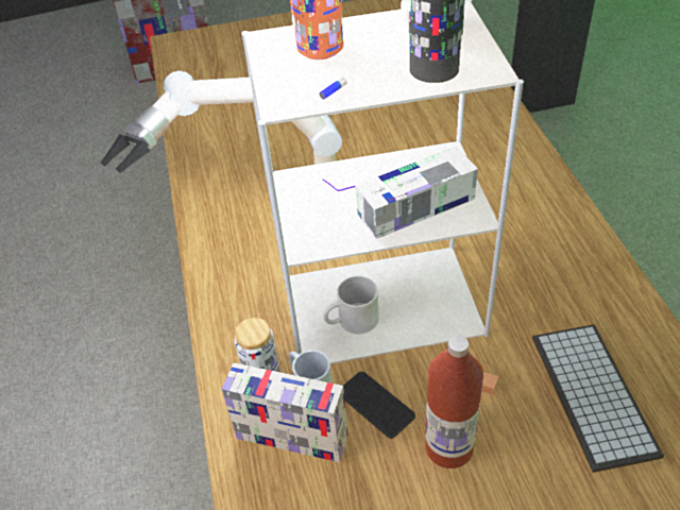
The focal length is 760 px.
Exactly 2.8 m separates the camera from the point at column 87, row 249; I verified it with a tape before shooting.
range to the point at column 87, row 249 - 2.8 m
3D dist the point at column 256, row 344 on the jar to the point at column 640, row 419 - 0.72 m
